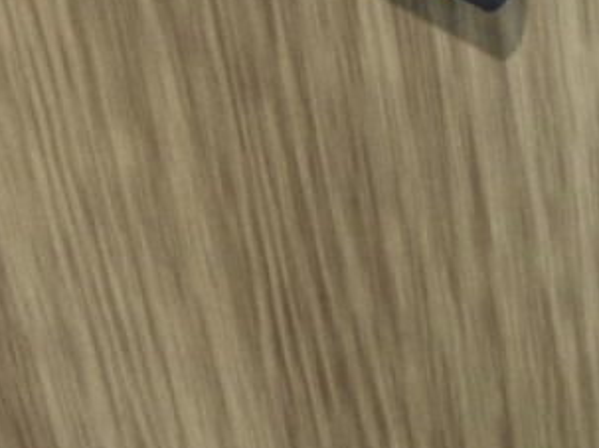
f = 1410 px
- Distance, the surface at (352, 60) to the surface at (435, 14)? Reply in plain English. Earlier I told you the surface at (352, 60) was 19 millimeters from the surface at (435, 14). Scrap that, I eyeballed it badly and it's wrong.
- I get 20 millimeters.
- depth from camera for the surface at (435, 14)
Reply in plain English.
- That's 296 millimeters.
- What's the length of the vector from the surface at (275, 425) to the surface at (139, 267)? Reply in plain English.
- Around 50 millimeters, point to point.
